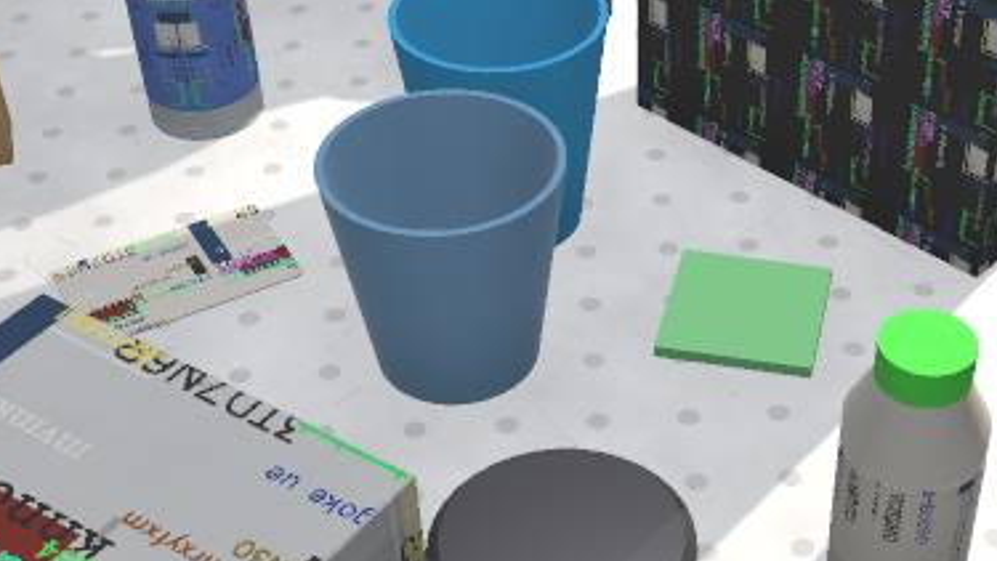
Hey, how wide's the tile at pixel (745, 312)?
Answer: Approximately 5.8 cm.
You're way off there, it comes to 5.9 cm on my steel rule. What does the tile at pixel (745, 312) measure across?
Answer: 5.9 cm.
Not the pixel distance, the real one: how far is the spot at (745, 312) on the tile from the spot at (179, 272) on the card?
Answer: Approximately 22.8 cm.
